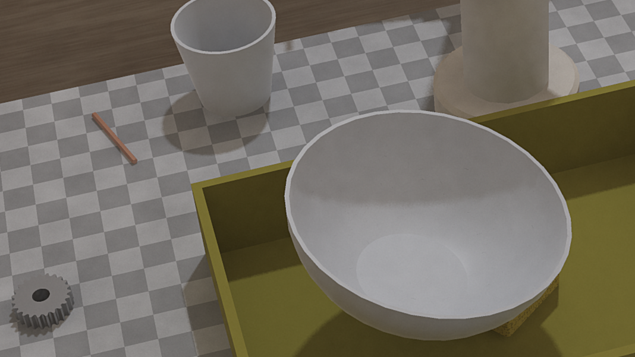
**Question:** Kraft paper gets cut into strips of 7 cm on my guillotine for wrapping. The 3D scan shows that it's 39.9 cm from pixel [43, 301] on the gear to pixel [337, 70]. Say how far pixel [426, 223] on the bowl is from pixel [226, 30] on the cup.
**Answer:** 36 cm.

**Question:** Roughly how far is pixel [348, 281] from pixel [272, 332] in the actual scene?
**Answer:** 10.3 cm.

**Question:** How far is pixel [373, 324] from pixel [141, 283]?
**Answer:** 28.8 cm.

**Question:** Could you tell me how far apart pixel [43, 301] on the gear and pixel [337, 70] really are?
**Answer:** 39.9 cm.

